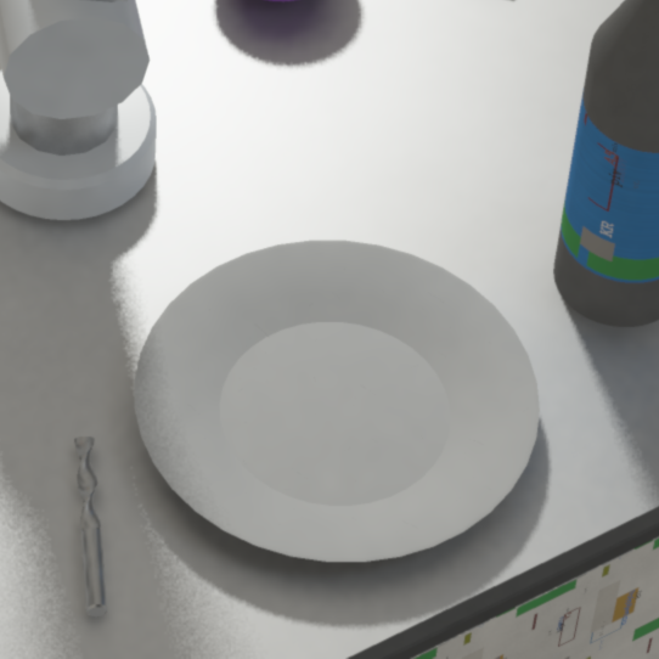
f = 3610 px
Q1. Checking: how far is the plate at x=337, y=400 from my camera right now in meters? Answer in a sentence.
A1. Measured from the camera, the plate at x=337, y=400 is 2.01 metres away.

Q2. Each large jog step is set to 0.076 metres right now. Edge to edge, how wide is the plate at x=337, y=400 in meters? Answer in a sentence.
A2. Measured across, the plate at x=337, y=400 comes to 0.22 metres.

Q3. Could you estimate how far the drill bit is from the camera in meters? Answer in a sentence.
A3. The camera sees the drill bit at a depth of 1.95 metres.

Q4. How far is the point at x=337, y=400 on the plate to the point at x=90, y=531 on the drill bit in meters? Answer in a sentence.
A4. The 3D distance between the point at x=337, y=400 on the plate and the point at x=90, y=531 on the drill bit comes to 0.17 metres.

